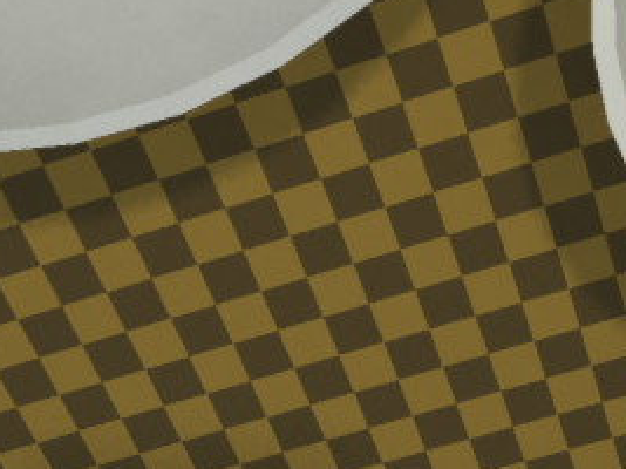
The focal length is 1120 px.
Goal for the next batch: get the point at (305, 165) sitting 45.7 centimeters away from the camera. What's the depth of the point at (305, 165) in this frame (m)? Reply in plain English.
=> The distance from the camera to the point at (305, 165) is 0.193m.
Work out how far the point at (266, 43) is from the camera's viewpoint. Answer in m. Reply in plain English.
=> Seen from the camera, the point at (266, 43) lies at a depth of 0.147m.
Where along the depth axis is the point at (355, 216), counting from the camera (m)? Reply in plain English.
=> Seen from the camera, the point at (355, 216) lies at a depth of 0.197m.
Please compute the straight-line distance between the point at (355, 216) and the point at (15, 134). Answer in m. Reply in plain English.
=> Between the point at (355, 216) and the point at (15, 134), the distance is 0.065m.
